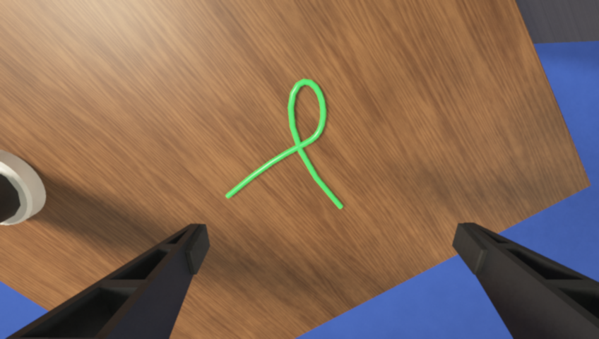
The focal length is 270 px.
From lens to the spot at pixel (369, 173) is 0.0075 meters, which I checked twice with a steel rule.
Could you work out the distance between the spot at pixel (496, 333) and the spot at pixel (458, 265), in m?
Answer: Around 0.519 meters.
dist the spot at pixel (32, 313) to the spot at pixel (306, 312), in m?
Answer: Around 1.694 meters.
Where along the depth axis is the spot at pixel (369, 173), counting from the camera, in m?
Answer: That 0.0075 meters doesn't fit this picture. I'd estimate 0.302 meters.
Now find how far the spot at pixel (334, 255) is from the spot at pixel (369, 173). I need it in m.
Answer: Around 0.122 meters.
